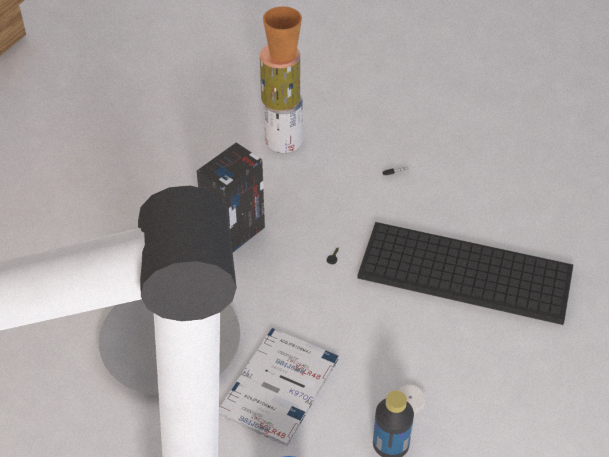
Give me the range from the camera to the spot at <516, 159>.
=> It's about 2.044 m away.
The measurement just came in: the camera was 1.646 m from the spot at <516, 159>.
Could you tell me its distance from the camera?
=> The answer is 1.646 m.
